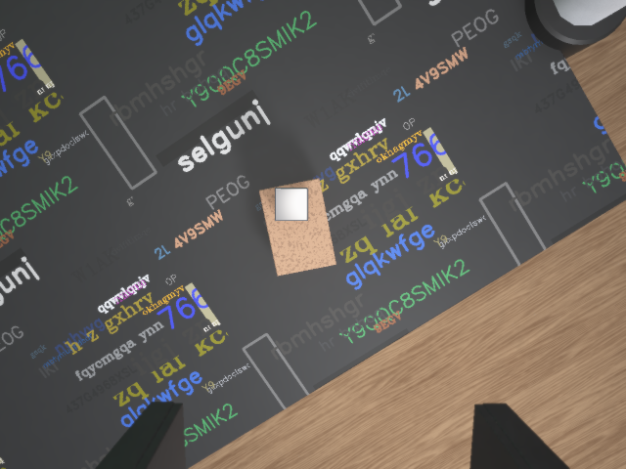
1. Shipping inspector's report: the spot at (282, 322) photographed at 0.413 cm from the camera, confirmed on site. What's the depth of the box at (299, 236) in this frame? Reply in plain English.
Estimated at 0.36 m.
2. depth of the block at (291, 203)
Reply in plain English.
I'd say 0.329 m.
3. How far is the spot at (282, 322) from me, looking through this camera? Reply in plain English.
It looks closer to 0.413 m, so I'd double-check that 0.413 cm.
